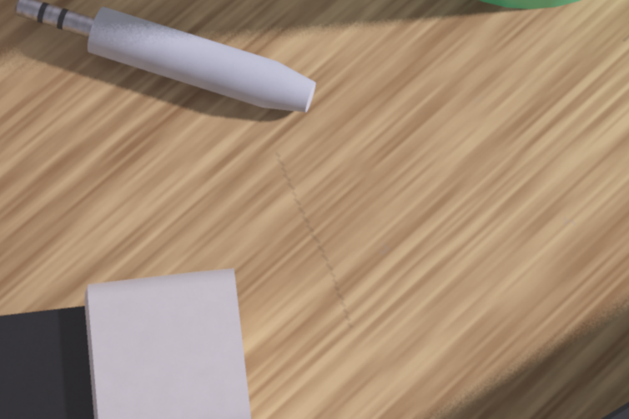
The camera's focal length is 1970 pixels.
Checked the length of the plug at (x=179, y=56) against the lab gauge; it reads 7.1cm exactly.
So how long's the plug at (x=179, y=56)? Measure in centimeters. 7.1cm
